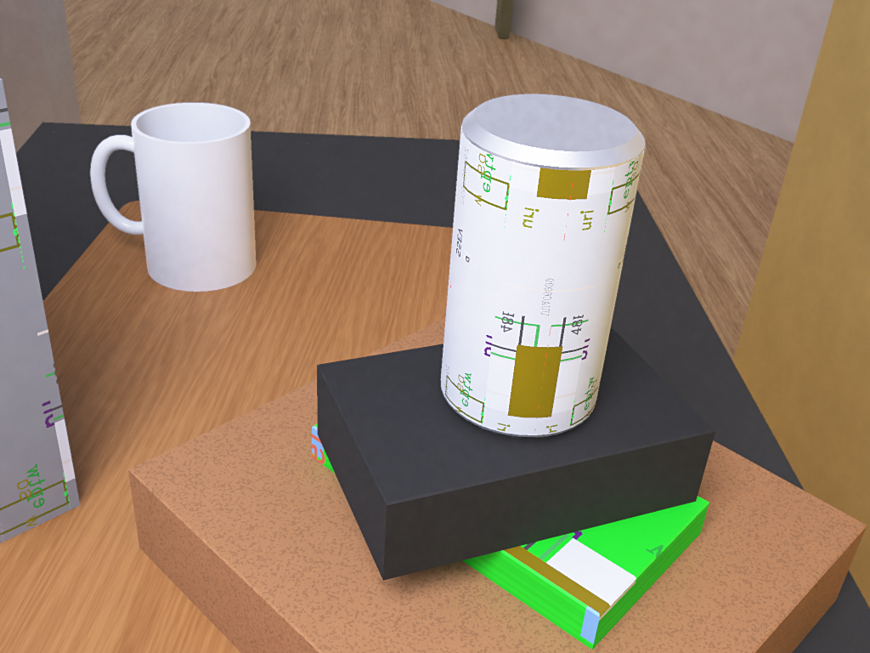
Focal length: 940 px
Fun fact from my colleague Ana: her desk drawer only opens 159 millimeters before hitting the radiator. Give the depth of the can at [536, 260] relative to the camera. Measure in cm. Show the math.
Real size ~ 13.2 cm
Edges: (519, 437), (557, 95)
Size in the image = sqrt((557 - 519)**2 + (437 - 95)**2) = 344 px
Distance = focal length * real size / size in the image = 940 * 13.2 / 344 = 36.1 cm
